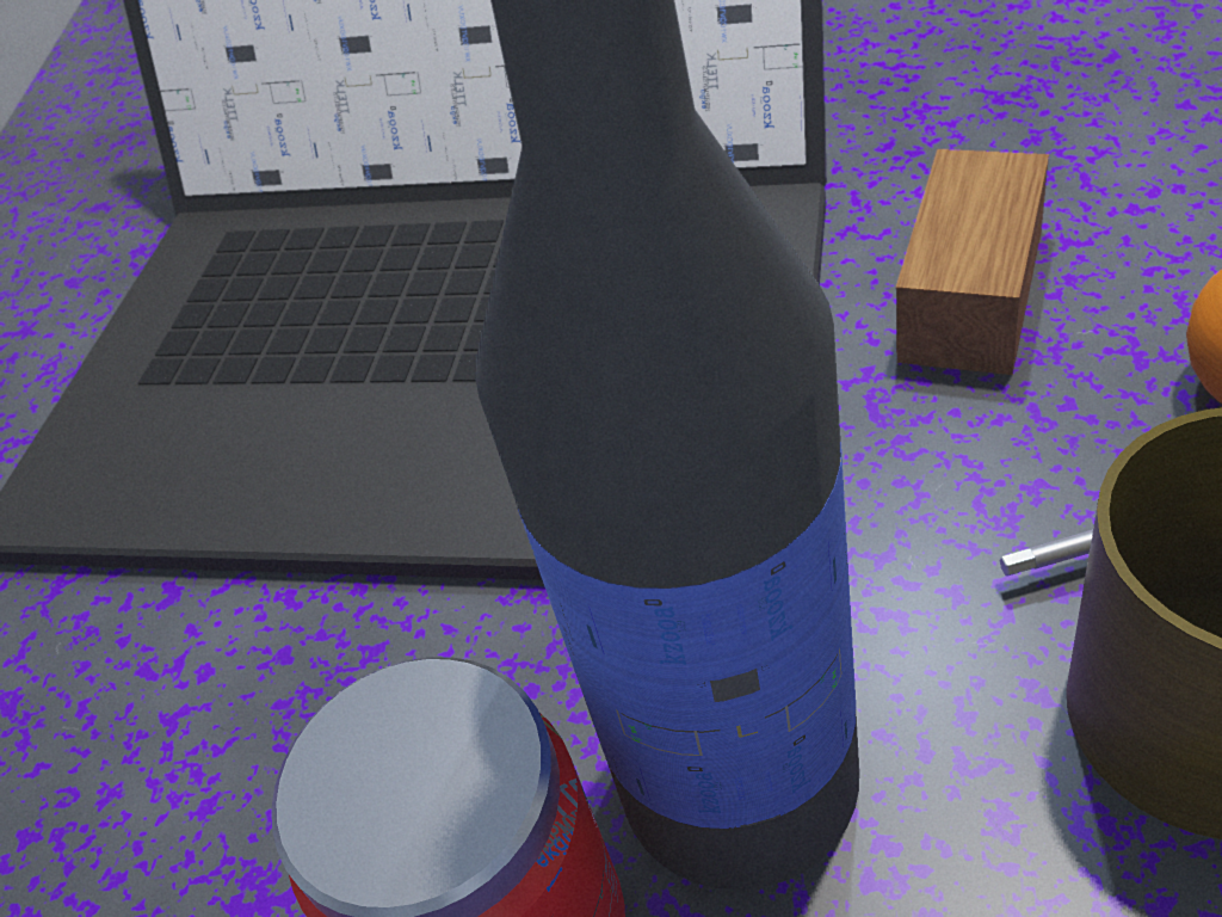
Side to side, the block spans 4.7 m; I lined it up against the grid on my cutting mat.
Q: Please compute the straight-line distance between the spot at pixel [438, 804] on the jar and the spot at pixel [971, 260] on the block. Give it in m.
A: 0.304 m
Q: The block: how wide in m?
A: It looks closer to 0.049 m, so I'd double-check that 4.7 m.
